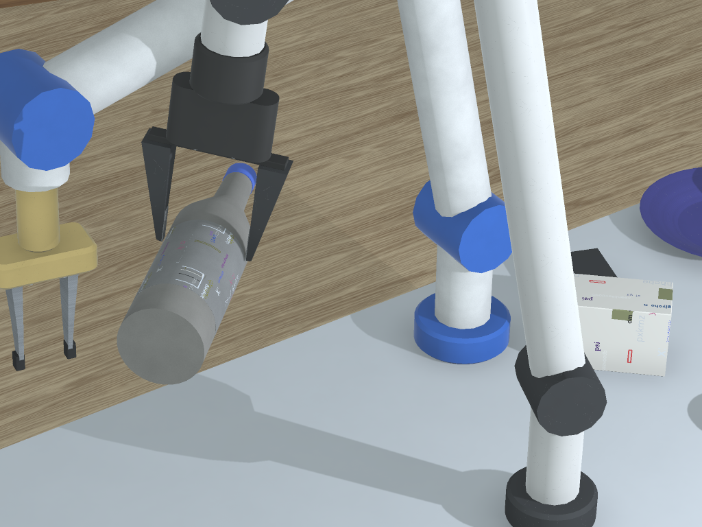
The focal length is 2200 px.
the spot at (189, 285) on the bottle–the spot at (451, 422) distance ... 0.57 meters
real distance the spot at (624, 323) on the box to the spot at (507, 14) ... 0.62 meters
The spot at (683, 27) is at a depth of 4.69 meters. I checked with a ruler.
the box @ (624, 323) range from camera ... 2.4 meters
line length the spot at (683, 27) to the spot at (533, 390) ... 2.7 meters
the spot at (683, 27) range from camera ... 4.69 meters
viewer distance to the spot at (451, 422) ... 2.36 meters
